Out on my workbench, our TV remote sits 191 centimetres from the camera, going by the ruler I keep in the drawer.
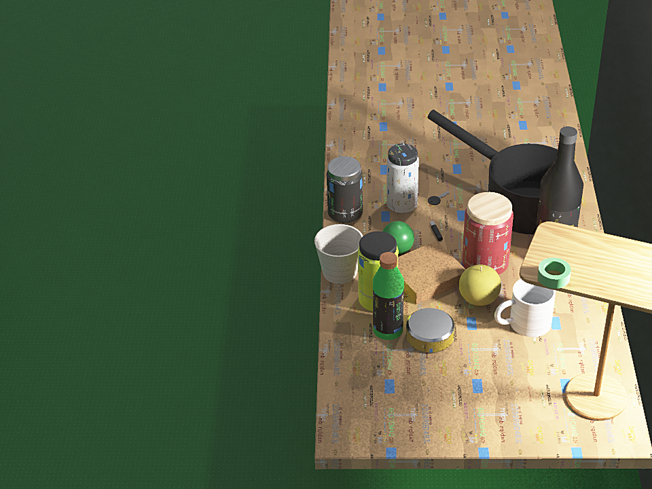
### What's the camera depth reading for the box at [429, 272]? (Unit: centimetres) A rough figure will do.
Roughly 233 centimetres.

